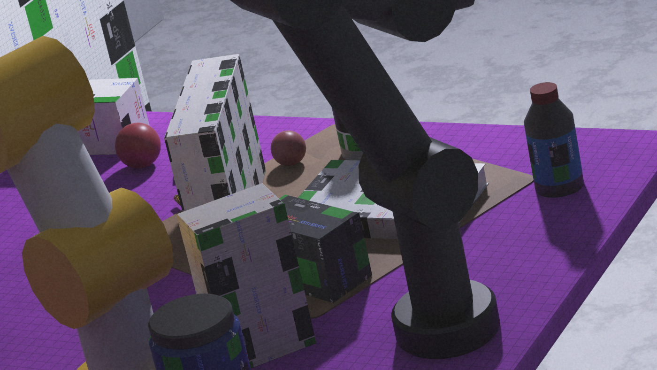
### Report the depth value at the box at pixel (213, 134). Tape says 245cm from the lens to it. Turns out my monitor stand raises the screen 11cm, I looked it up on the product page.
245cm

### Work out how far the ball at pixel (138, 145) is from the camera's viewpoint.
275cm

